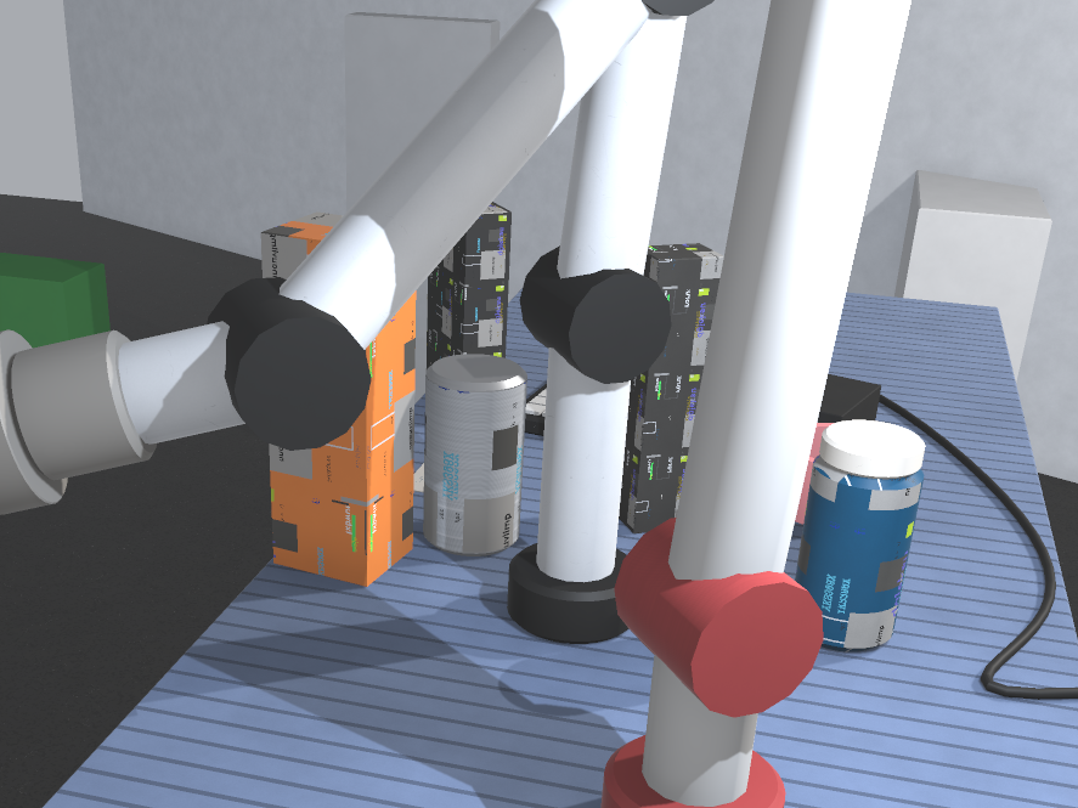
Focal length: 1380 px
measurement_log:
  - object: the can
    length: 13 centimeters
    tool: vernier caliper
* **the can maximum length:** 13 centimeters.
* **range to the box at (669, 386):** 90 centimeters.
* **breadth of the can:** 6 centimeters.
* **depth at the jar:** 77 centimeters.
